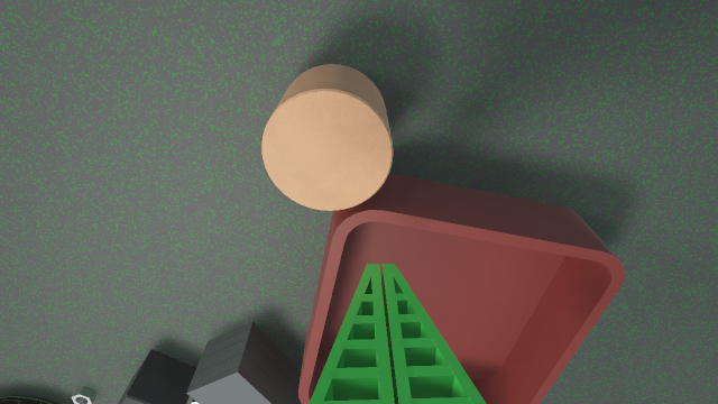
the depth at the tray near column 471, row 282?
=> 0.249 metres
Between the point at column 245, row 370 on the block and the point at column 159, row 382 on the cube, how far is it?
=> 0.072 metres
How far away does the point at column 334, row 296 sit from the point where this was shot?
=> 0.255 metres
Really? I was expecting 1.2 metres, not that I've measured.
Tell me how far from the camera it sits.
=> 0.255 metres
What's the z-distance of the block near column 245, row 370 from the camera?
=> 0.241 metres
